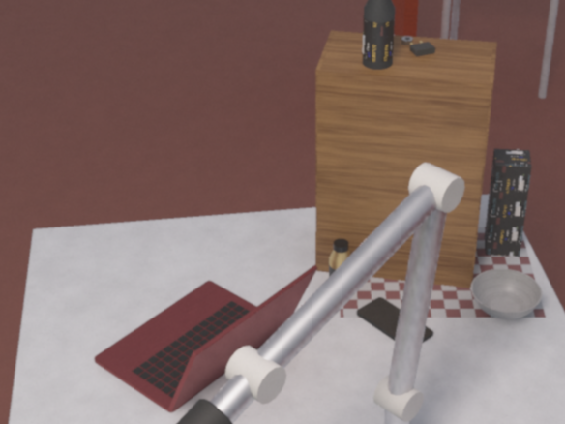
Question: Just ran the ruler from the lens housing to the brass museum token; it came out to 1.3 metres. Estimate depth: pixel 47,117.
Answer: 4.05 metres

